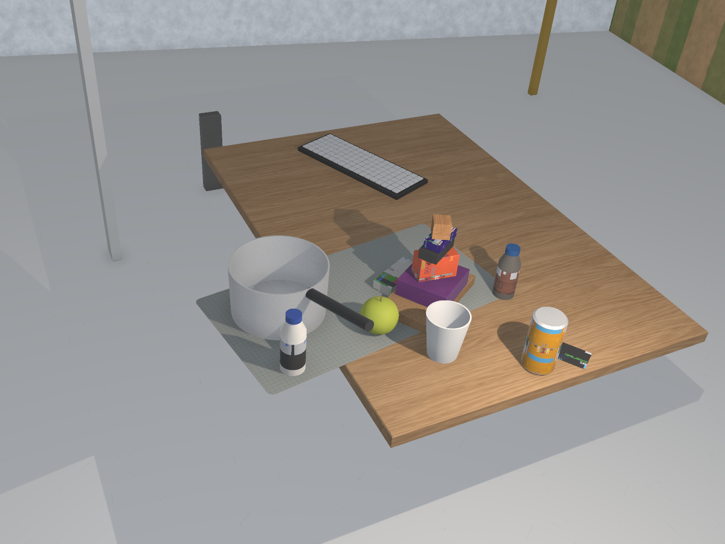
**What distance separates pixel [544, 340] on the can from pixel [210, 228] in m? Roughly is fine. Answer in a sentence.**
It's about 2 metres.

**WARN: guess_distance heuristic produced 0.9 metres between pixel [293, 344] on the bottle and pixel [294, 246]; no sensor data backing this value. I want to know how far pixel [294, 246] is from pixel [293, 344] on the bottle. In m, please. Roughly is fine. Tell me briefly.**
~0.3 metres

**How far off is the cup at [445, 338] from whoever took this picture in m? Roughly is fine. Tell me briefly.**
Maybe 1.4 metres.

